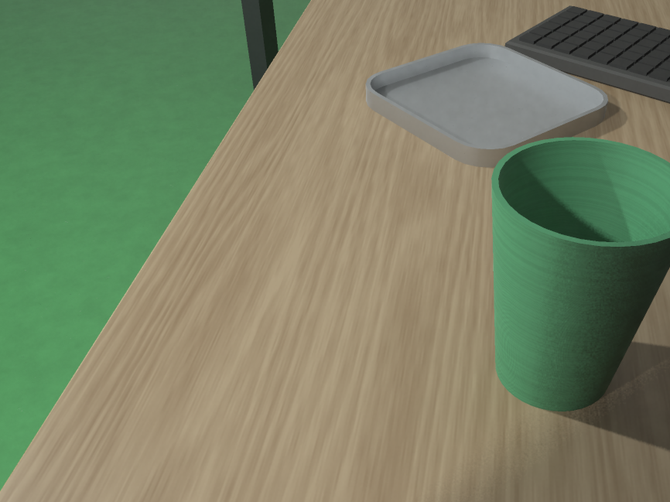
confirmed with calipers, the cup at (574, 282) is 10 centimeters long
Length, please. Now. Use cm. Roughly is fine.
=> 10 centimeters.
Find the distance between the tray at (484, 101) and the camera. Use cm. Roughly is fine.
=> About 47 centimeters.
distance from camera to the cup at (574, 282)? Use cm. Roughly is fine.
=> About 23 centimeters.
